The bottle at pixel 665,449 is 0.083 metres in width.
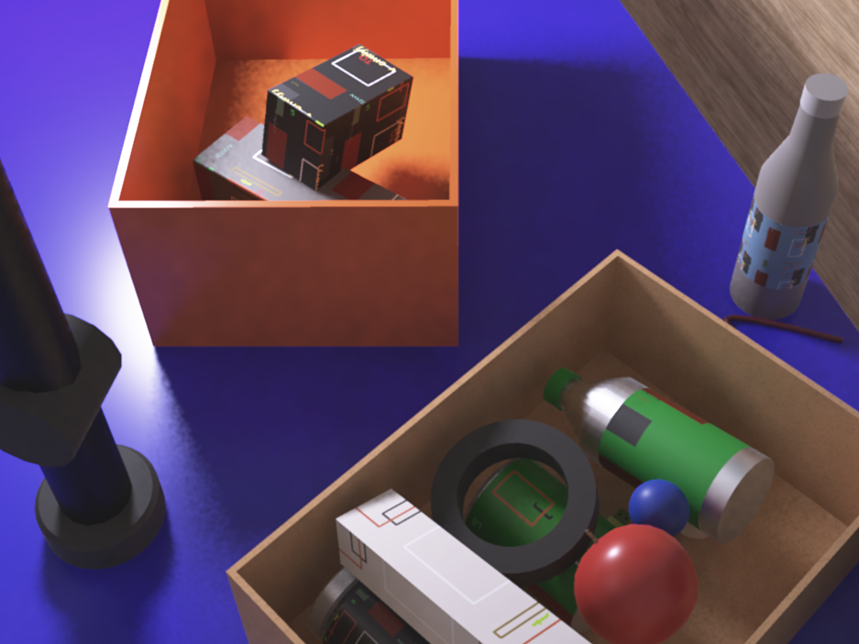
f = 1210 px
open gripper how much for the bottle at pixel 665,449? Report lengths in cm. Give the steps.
True size = 8.3 cm (from the question)
There's nothing to calculate: the width is 8.3 cm.
